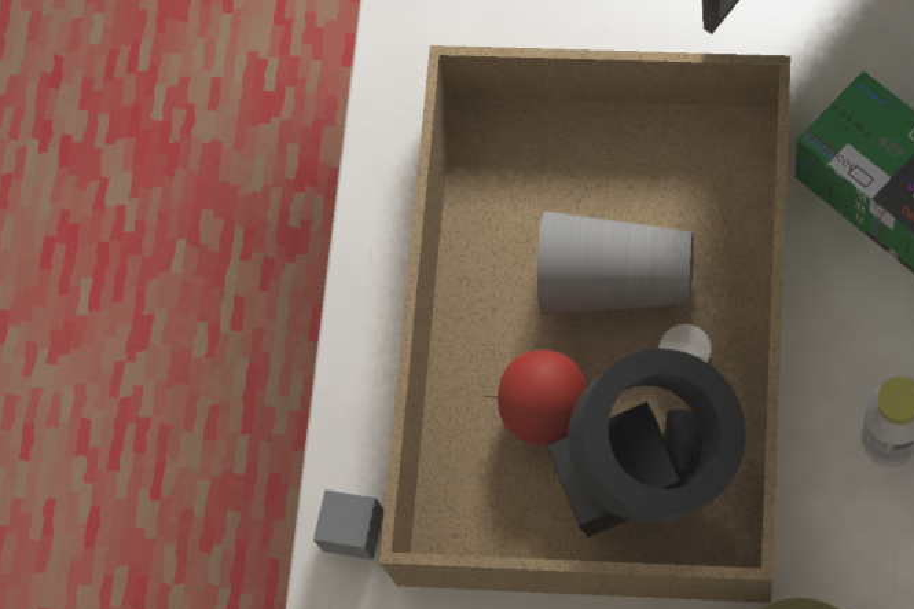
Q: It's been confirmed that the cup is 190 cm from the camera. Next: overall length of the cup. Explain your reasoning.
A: Depth ≈ 190.0 cm (given)
Edge pixels: (538, 263), (692, 263)
Size in pixels = 692 - 538 = 154 px
Focal length ≈ 2070 px
Actual size = depth × size in pixels / focal length = 190.0 × 154 / 2070 = 14.1 cm
